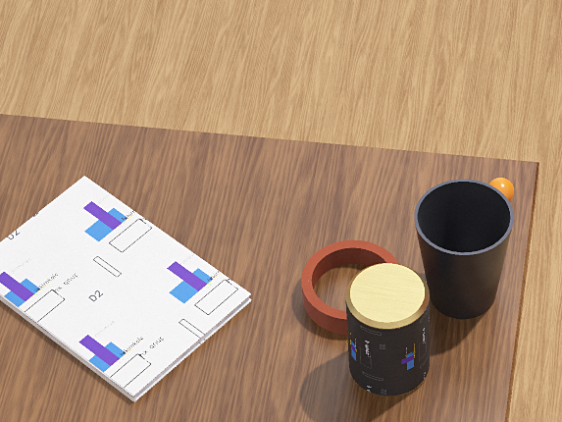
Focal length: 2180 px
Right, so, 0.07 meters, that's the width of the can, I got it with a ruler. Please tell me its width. 0.07 meters
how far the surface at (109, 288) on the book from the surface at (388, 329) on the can approx. 0.3 meters
